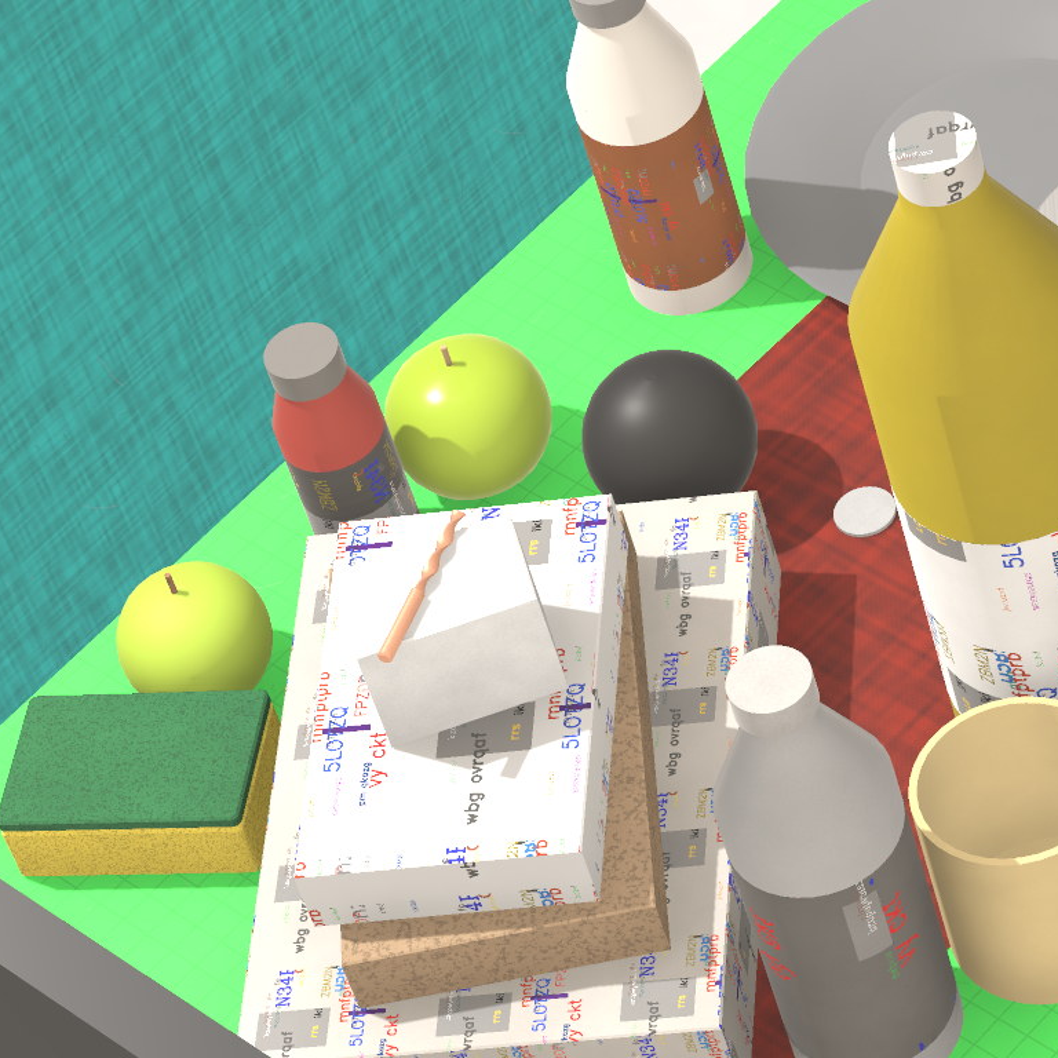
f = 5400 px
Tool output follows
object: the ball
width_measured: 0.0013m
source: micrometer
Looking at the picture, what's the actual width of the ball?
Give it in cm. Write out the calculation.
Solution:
0.0013m can't be right, so I'll go by the picture.
Distance ≈ 212.1 cm
Endpoints: (581, 432), (754, 415)
Apparent size = √((754 - 581)² + (432 - 415)²) = 174 px
Physical size = distance × apparent size / focal length = 212.1 × 174 / 5400 = 6.8 cm
